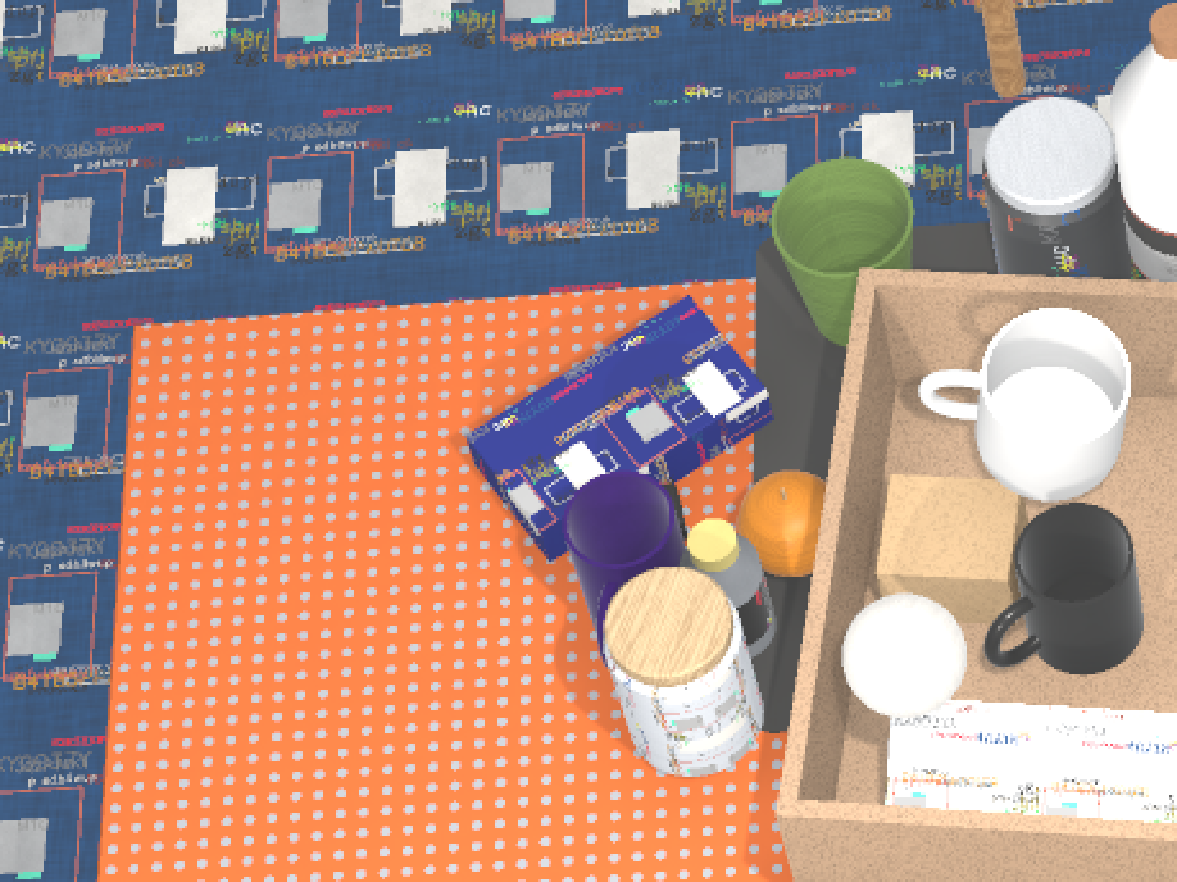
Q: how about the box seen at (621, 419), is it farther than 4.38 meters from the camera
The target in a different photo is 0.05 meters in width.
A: nope
